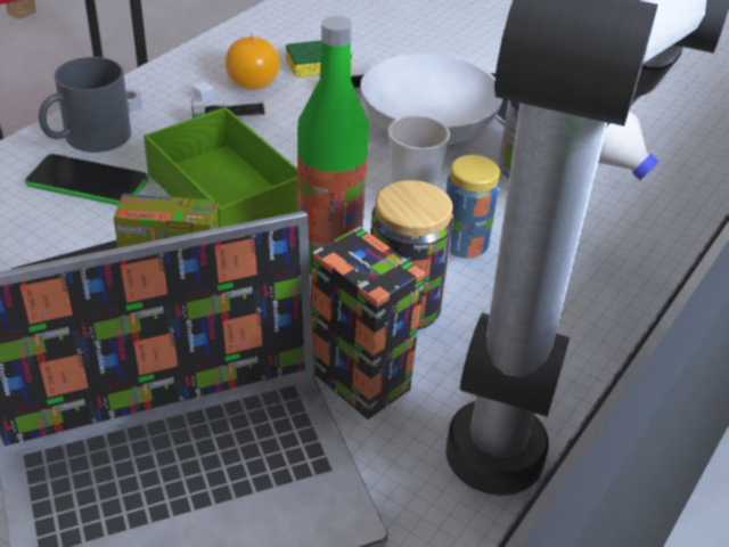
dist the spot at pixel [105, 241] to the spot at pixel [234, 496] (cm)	41.2
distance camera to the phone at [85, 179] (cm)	121.4
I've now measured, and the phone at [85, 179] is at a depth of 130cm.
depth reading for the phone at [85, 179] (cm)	130
